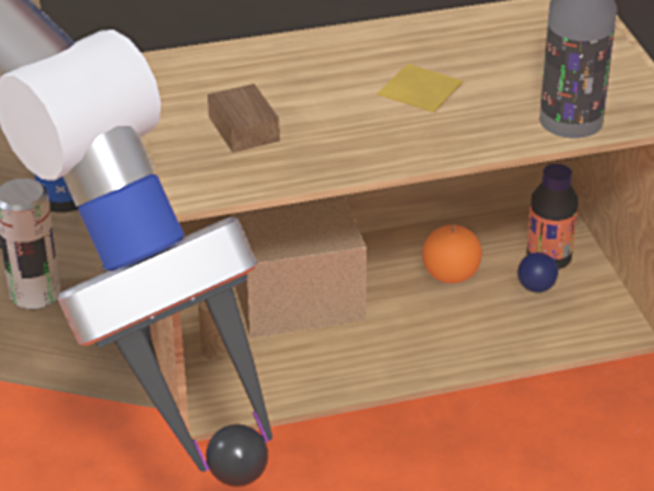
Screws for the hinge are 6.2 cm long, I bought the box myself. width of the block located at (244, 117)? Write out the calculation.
Distance from the camera ≈ 150.8 cm
Edge pixels: (214, 125), (273, 110)
Size in the image = √((273 − 214)² + (125 − 110)²) = 61 px
Focal length ≈ 1700 px
True size = distance from the camera × size in the image ÷ focal length = 150.8 × 61 ÷ 1700 = 5.4 cm
